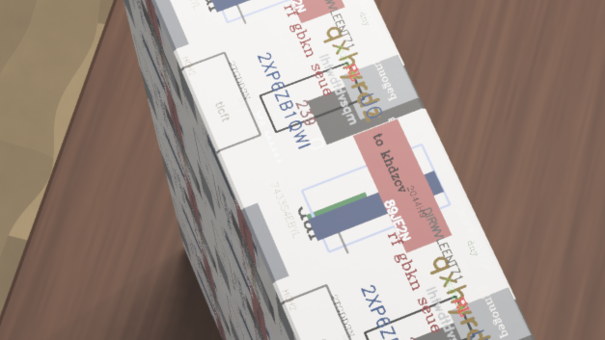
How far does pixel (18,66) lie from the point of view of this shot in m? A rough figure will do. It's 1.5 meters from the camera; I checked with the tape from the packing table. 1.5 meters from the camera.
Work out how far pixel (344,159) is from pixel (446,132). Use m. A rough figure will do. It comes to 0.32 meters.
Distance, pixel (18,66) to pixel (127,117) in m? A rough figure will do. 0.74 meters
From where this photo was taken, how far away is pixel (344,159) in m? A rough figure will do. 0.46 meters.
